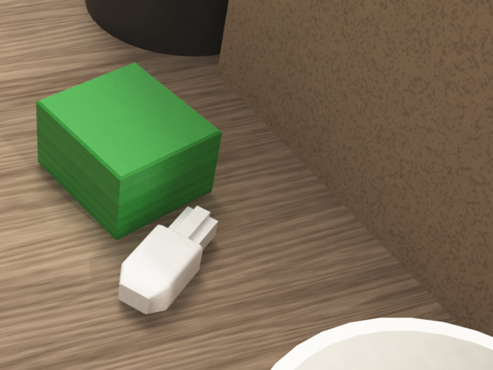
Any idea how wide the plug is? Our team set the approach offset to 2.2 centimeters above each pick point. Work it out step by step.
Depth ≈ 25.9 cm
Endpoints: (144, 239), (191, 277)
Span in the image = sqrt((191 - 144)^2 + (277 - 239)^2) = 60 px
Focal length ≈ 830 px
True span = depth * span in the image / focal length = 25.9 * 60 / 830 = 1.9 cm
